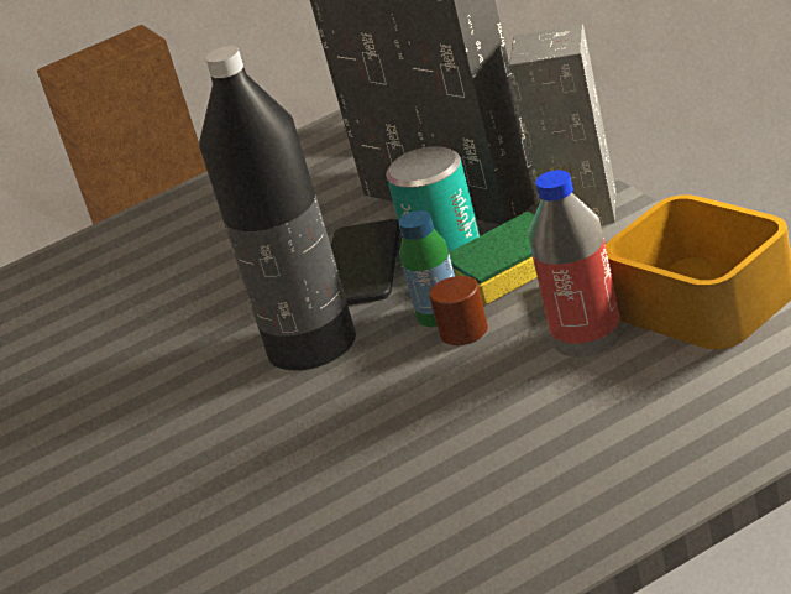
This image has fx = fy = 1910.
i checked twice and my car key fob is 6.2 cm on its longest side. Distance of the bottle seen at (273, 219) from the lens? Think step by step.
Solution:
True span ≈ 31.7 cm
Endpoints: (219, 49), (321, 366)
Span in pixels = √((321 - 219)² + (366 - 49)²) = 333 px
Depth = focal length · true span / span in pixels = 1910 · 31.7 / 333 = 181.8 cm
